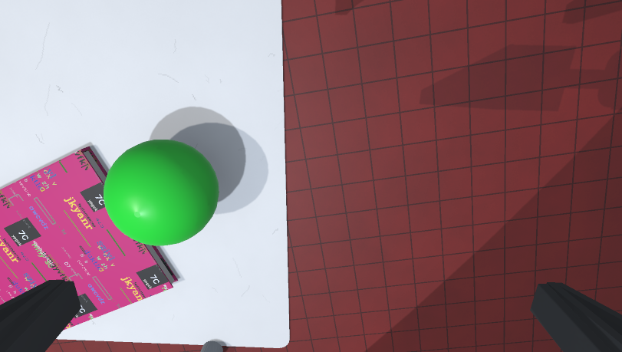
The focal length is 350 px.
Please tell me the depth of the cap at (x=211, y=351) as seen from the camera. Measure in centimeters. 29.4 centimeters.
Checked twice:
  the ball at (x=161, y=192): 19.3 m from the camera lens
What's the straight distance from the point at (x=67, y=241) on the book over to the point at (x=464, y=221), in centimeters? About 29.6 centimeters, straight-line.
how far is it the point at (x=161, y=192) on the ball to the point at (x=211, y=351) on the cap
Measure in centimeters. They're about 17 centimeters apart.
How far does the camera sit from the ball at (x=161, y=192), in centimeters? That 19.3 m doesn't fit this picture. I'd estimate 19.3 centimeters.
